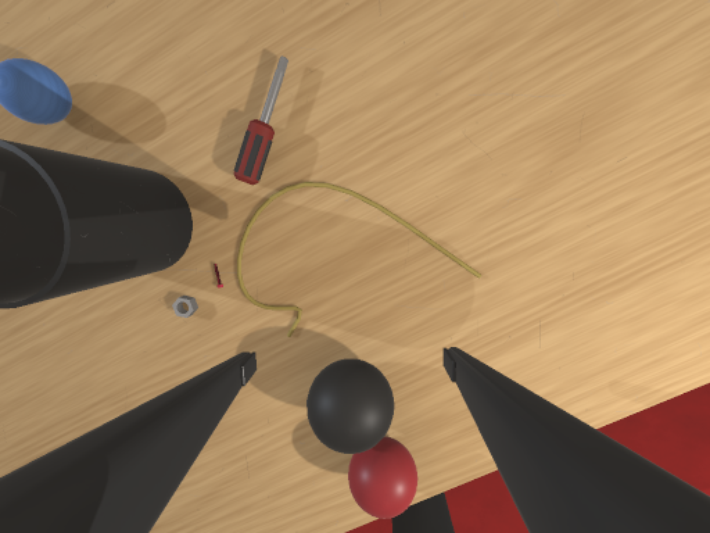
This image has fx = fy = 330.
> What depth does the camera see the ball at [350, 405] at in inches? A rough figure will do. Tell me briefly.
About 9 in from the camera.
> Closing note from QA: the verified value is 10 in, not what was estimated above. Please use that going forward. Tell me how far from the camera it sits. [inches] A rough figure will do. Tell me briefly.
From what you told me, 10 in.
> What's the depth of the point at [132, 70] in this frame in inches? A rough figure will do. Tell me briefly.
Depth: 12 in.
